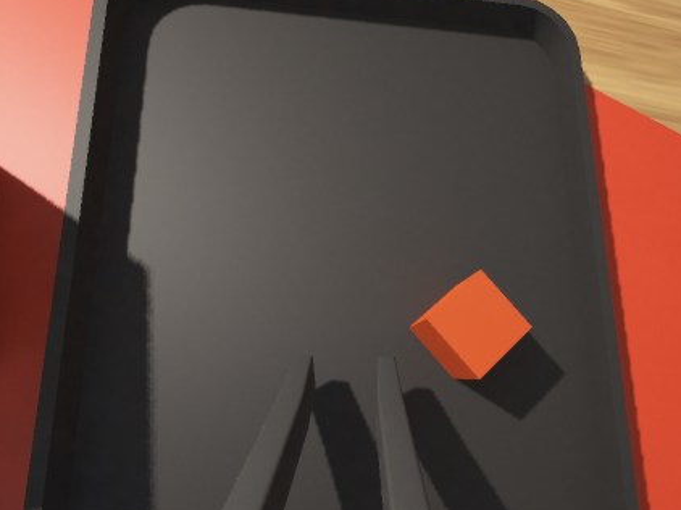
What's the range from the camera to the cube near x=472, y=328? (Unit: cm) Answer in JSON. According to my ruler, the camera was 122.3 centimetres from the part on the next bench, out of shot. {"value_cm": 12.1}
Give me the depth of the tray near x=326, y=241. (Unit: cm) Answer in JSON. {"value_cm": 15.3}
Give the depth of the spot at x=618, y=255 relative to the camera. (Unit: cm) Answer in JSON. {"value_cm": 16}
